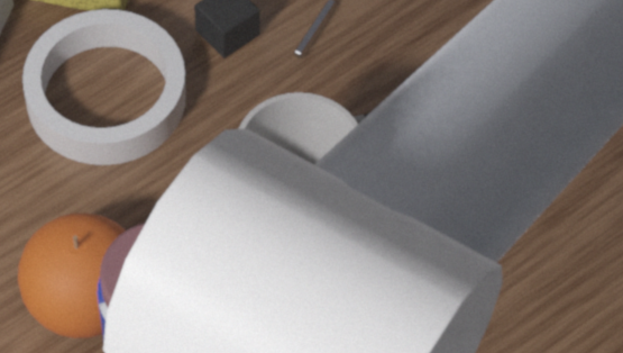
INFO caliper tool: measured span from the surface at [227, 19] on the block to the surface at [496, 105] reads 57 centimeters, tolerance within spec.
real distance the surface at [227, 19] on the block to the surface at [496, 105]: 57 centimeters
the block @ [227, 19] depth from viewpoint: 117.5 centimeters
